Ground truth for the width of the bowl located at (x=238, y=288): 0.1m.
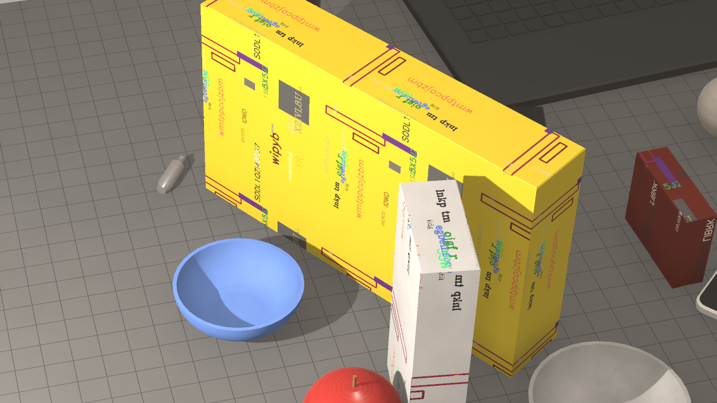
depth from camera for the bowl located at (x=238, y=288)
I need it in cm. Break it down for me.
Real size = 10.0 cm (from the question)
Endpoints: (173, 289), (303, 289)
Size in pixels = 303 - 173 = 130 px
Focal length ~ 1760 px
Depth = focal length * real size / size in pixels = 1760 * 10.0 / 130 = 135.4 cm
